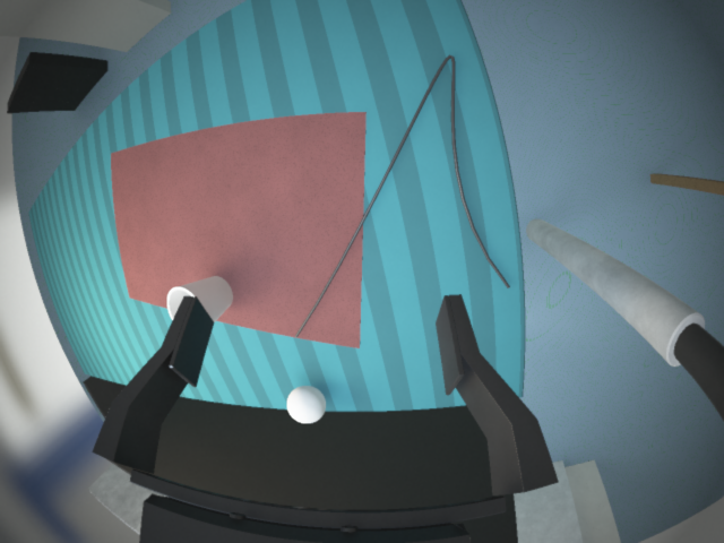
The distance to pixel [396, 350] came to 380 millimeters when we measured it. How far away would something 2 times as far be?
That would be 760 millimeters.

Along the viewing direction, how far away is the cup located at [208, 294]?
Depth: 360 millimeters.

